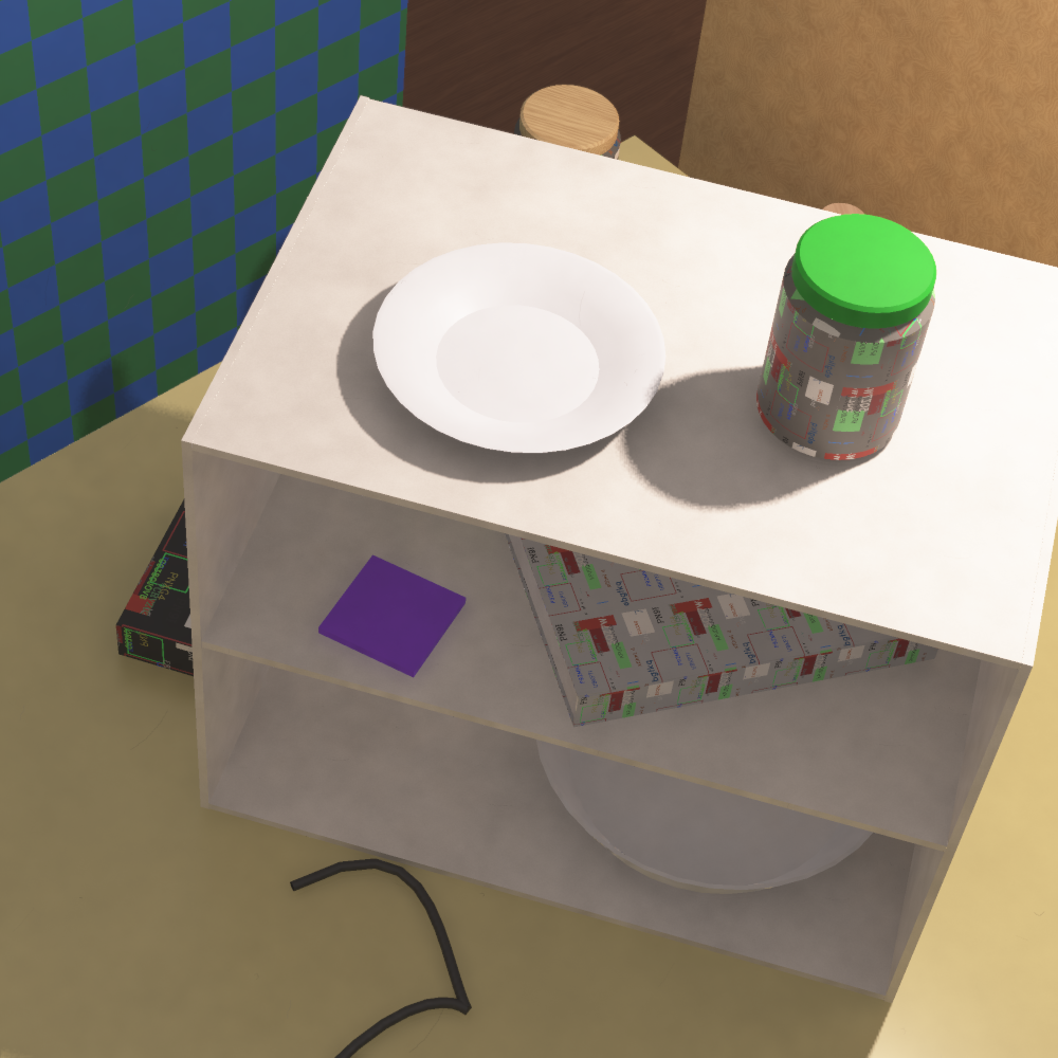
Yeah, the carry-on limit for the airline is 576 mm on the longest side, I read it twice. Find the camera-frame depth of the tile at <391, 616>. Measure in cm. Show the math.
Physical size ≈ 6.5 cm
Edges: (344, 592), (441, 638)
Apparent size = sqrt((441 - 344)^2 + (638 - 592)^2) = 107 px
Focal length ≈ 2290 px
Distance = focal length * physical size / apparent size = 2290 * 6.5 / 107 = 139.1 cm
